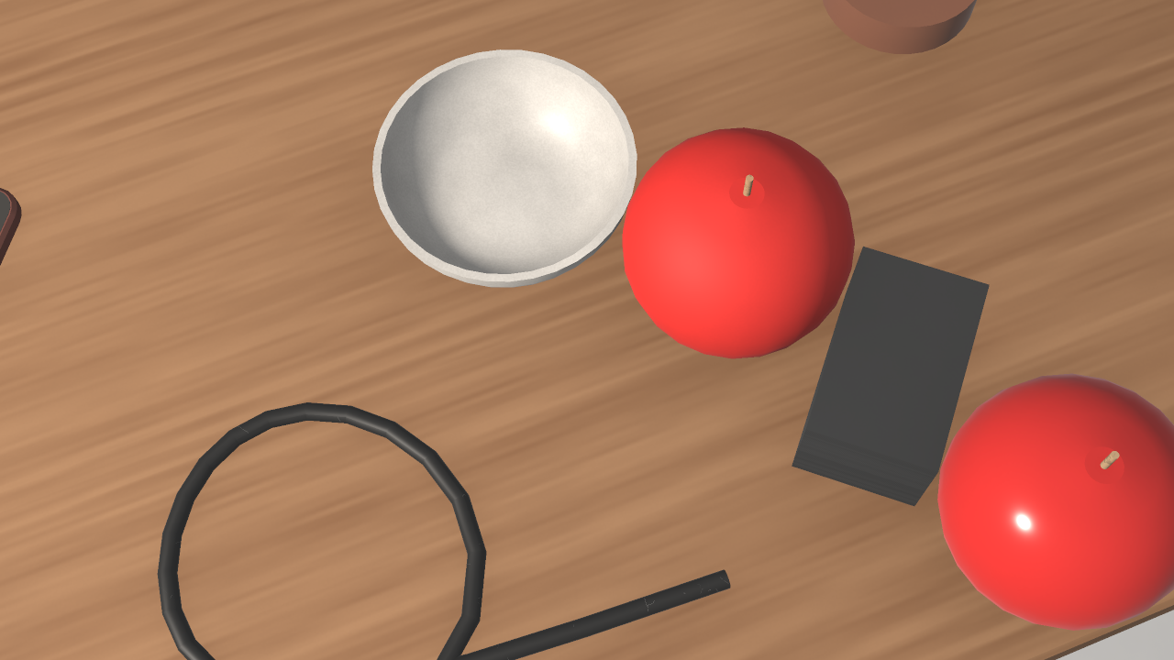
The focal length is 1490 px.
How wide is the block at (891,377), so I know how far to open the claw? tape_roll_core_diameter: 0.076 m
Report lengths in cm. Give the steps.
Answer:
Distance from the camera ≈ 50.2 cm
Edge pixels: (826, 356), (958, 397)
Span in the image = √((958 − 826)² + (397 − 356)²) = 138 px
Actual span = distance from the camera × span in the image ÷ focal length = 50.2 × 138 ÷ 1490 = 4.6 cm
